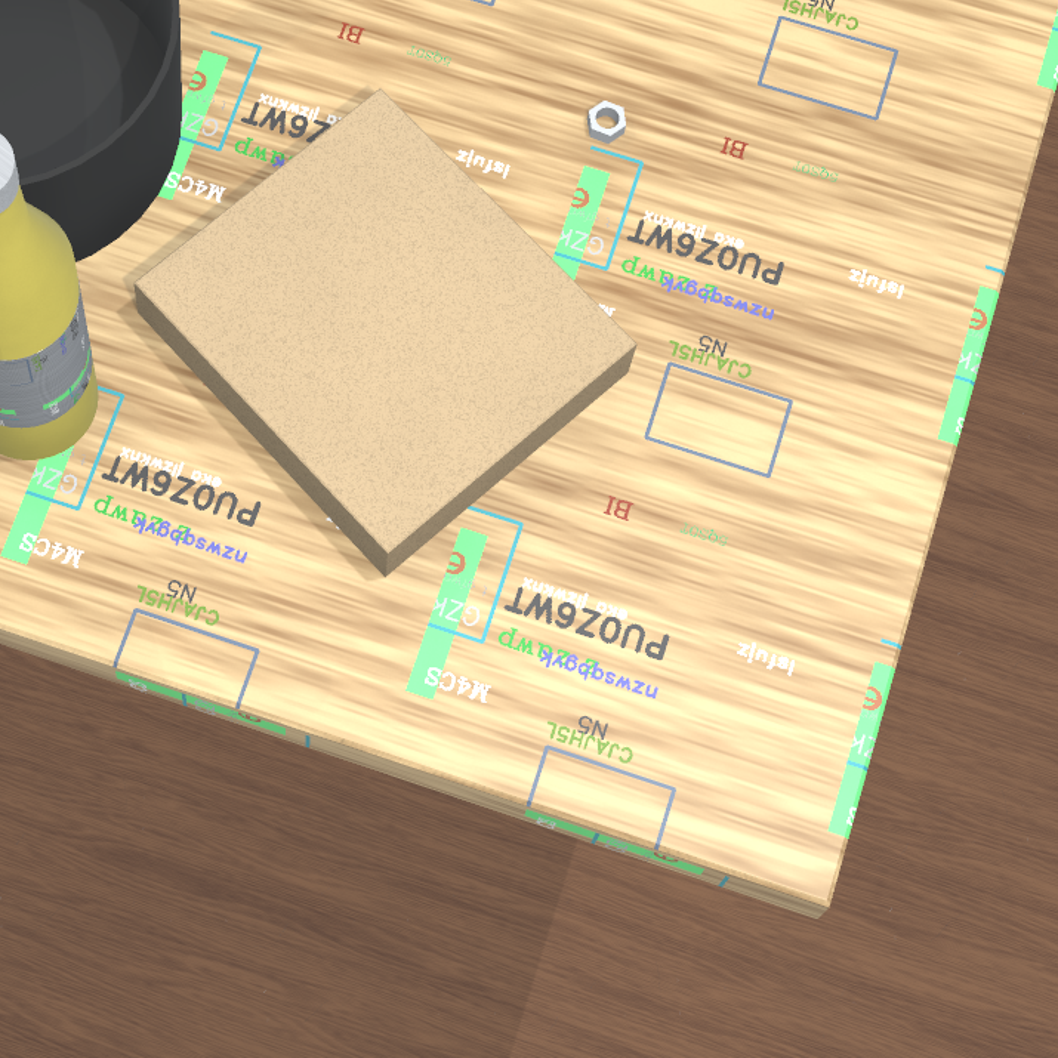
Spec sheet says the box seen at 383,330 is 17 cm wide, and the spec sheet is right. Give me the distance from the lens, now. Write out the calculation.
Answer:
Physical span = 17.0 cm, as given
Opposite edges: (255, 187), (515, 465)
Apparent span = sqrt((515 - 255)^2 + (465 - 187)^2) = 381 px
Focal length: about 2630 px
Distance from the camera = focal length * physical span / apparent span = 2630 * 17.0 / 381 = 117.3 cm
